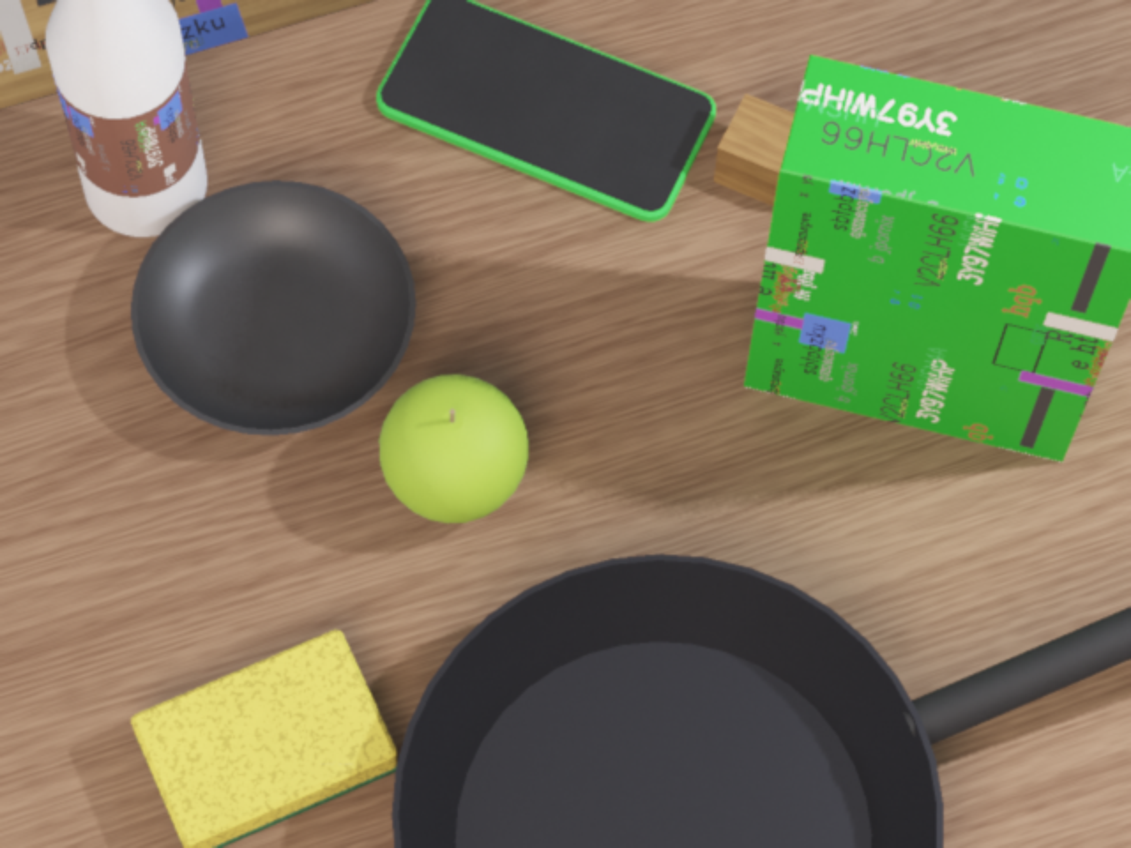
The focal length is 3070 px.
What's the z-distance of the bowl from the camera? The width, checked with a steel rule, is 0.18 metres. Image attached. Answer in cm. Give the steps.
Physical size = 18.0 cm (your figure)
Edge pixels: (131, 308), (414, 308)
Size in pixels = 414 − 131 = 283 px
Distance from the camera = focal length × physical size / size in pixels = 3070 × 18.0 / 283 = 195.3 cm
